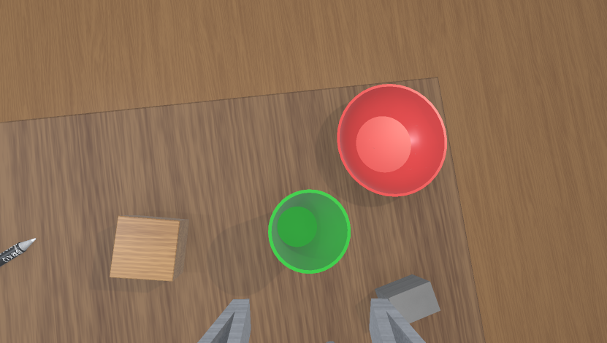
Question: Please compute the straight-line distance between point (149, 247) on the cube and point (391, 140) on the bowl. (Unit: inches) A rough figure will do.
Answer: 12 inches

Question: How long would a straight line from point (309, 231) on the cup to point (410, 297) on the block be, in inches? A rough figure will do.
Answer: 5 inches

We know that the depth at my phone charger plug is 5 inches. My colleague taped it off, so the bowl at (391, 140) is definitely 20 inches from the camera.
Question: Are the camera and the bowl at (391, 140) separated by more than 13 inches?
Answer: Yes

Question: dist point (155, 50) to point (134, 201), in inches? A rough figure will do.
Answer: 41 inches

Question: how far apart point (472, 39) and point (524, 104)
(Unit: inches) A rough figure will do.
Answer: 13 inches

